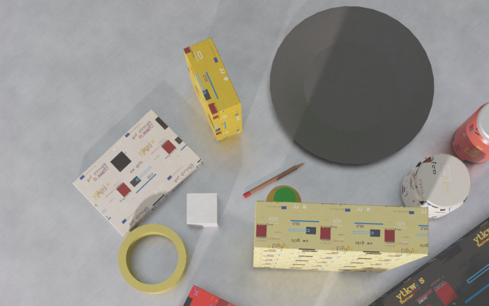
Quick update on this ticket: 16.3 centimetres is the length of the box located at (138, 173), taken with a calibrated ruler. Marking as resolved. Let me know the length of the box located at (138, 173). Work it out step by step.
Physical size = 16.3 cm (as stated)
Answer: 16.3 cm
